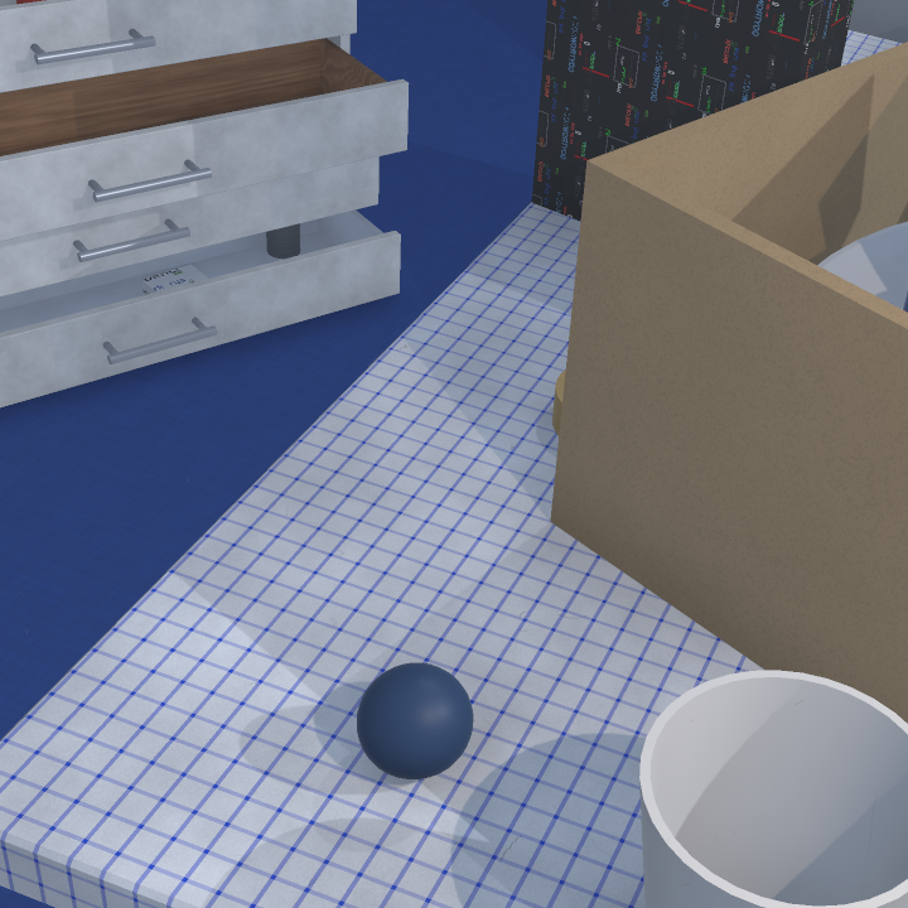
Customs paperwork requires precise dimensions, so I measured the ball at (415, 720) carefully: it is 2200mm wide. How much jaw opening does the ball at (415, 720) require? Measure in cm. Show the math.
2200mm can't be right, so I'll go by the picture.
Depth ≈ 51.4 cm
Edges: (357, 720), (472, 720)
Apparent size = 472 − 357 = 115 px
Focal length ≈ 1520 px
Real size = depth × apparent size / focal length = 51.4 × 115 / 1520 = 3.9 cm
